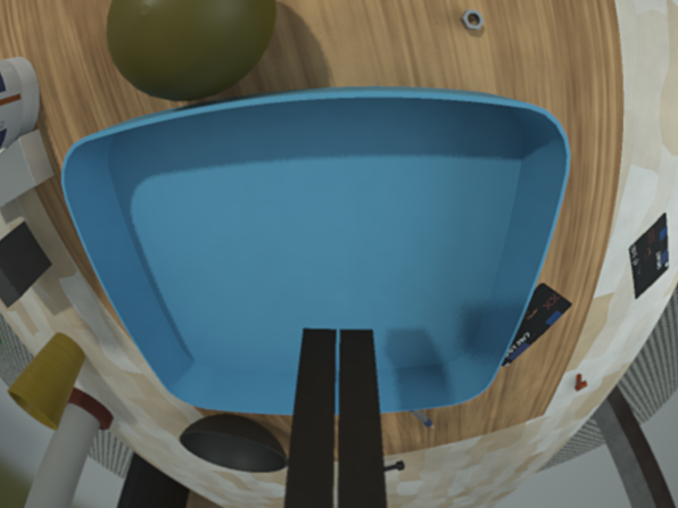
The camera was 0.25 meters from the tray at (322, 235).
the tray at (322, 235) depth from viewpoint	0.25 meters.
